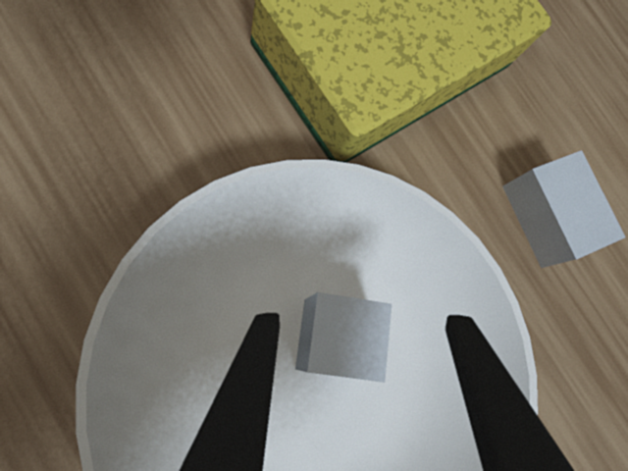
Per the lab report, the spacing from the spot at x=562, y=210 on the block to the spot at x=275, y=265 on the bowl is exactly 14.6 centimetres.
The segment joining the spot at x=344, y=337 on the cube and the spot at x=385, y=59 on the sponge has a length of 12.8 centimetres.
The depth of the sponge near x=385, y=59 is 23.3 centimetres.
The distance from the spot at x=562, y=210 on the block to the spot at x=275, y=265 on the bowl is 14.6 centimetres.
